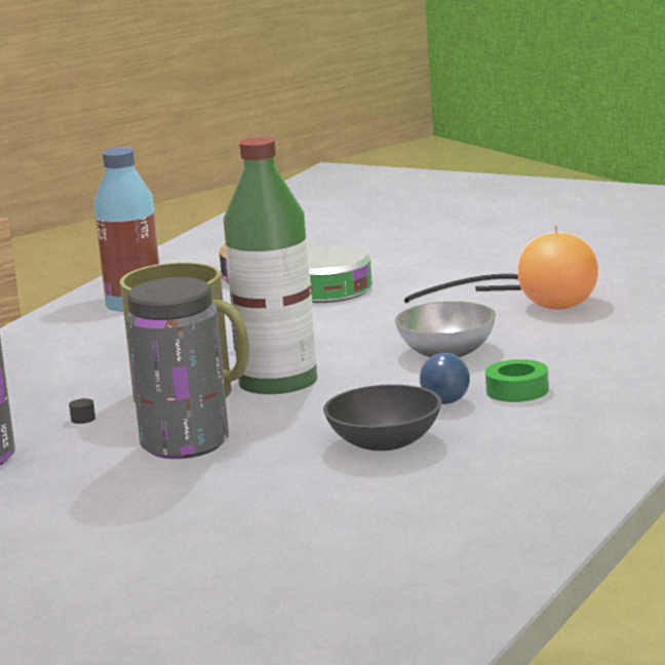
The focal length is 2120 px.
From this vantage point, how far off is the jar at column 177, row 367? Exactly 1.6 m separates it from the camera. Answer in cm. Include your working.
Distance from the camera = 160.0 cm (given)
So the depth is 160.0 cm.
